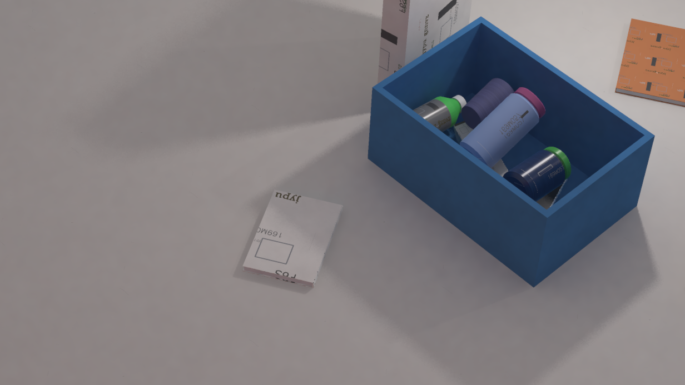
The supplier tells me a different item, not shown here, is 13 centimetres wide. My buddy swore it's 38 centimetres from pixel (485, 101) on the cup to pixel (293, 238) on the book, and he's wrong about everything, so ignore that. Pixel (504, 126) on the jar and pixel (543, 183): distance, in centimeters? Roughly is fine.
~12 centimetres
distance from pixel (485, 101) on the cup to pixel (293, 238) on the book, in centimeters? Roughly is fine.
~40 centimetres
